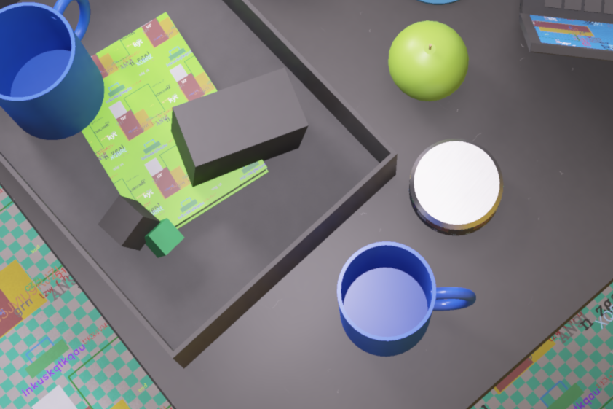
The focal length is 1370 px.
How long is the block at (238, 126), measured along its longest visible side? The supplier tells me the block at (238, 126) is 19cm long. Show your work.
Physical size = 19.0 cm, as given
There's nothing to calculate: the length is 19.0 cm.
